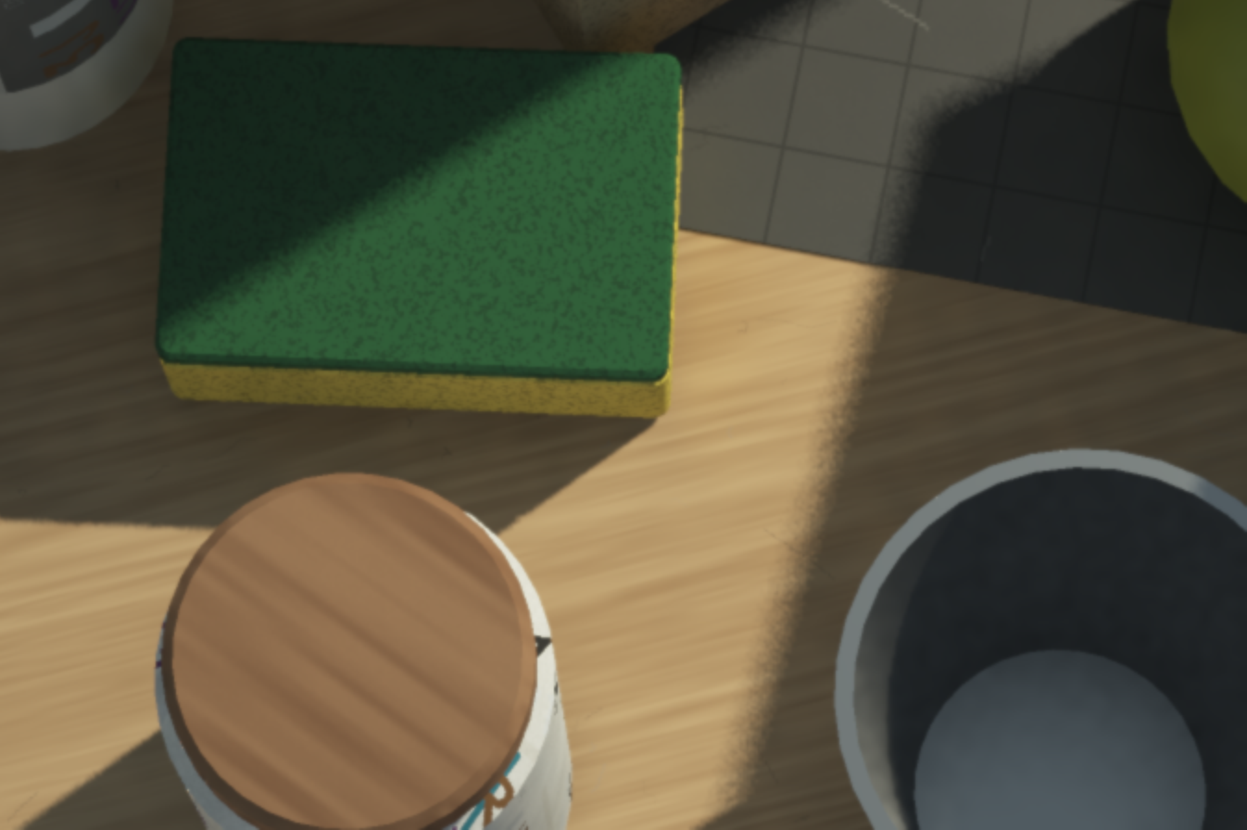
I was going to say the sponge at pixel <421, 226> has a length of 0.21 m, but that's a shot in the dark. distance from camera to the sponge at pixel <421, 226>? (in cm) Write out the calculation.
Real size ≈ 9.0 cm
Opposite edges: (163, 216), (678, 236)
Size in pixels = √((678 − 163)² + (236 − 216)²) = 515 px
Focal length ≈ 6800 px
Distance from the camera = focal length × real size / size in pixels = 6800 × 9.0 / 515 = 118.8 cm
